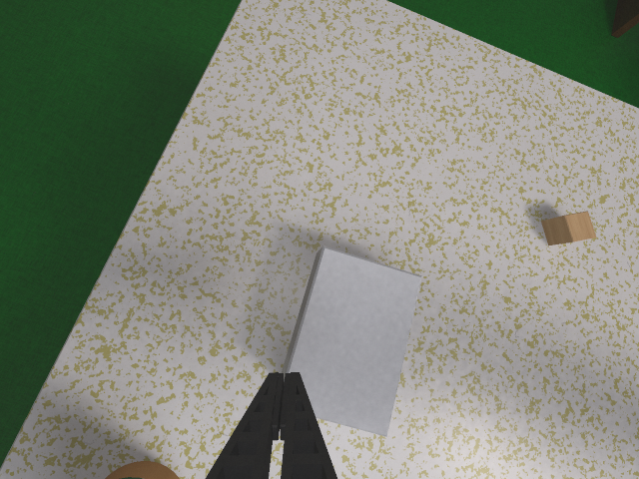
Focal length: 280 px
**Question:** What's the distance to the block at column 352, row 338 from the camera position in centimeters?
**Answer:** 15.8 cm

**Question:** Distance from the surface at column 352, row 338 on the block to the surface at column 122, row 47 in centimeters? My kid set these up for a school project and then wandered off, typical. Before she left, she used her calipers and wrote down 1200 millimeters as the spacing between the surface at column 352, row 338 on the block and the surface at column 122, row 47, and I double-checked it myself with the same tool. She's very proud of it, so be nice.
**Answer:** 120 cm

